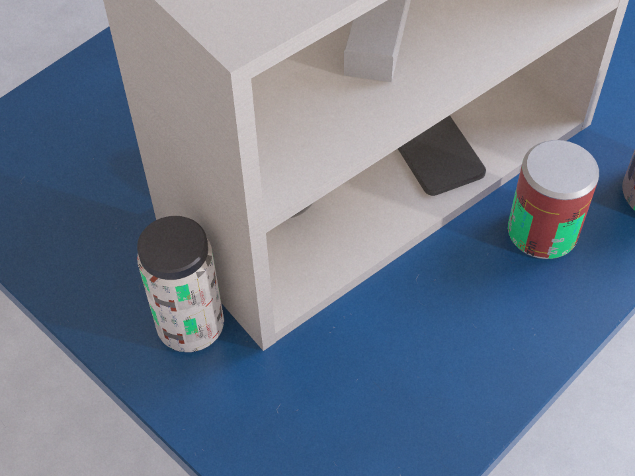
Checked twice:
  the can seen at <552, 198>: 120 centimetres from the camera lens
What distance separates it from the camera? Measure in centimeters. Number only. 120
